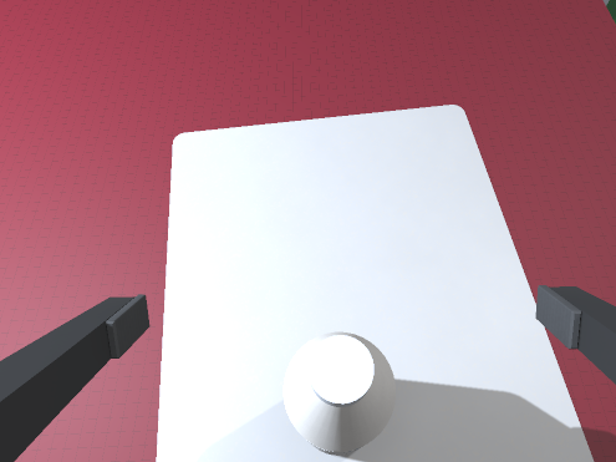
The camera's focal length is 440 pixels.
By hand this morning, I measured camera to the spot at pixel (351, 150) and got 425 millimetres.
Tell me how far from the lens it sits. 425 millimetres
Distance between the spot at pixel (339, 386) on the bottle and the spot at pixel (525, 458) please About 211 millimetres
